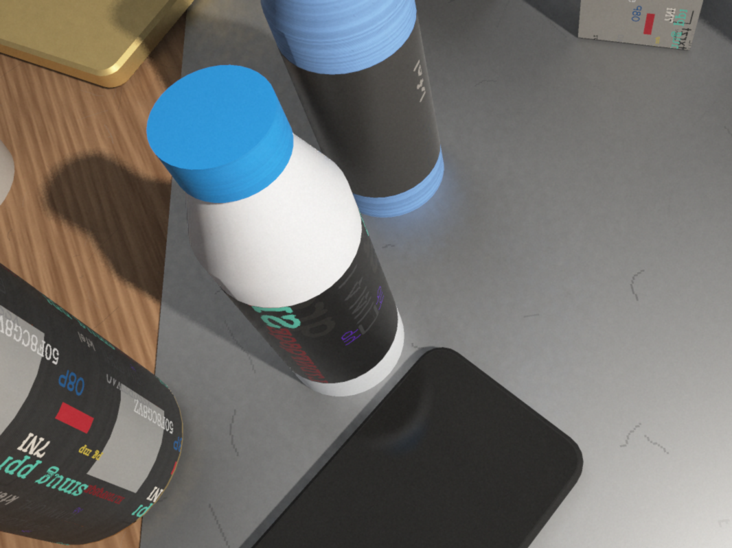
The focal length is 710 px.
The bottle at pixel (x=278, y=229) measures 44 mm across.
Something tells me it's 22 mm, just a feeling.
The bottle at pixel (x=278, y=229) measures 44 mm across.
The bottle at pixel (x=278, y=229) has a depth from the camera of 173 mm.
